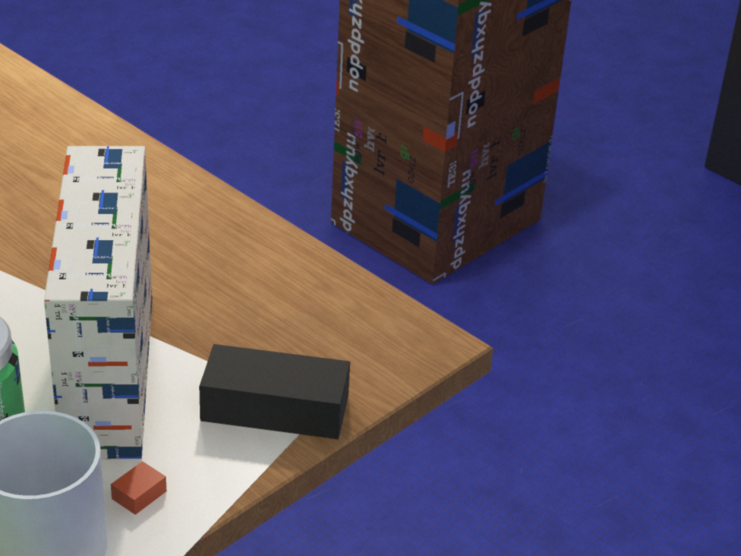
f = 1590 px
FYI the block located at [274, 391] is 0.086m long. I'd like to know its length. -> 0.086m
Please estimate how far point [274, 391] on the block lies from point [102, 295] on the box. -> 0.13m
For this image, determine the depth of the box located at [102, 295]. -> 0.84m
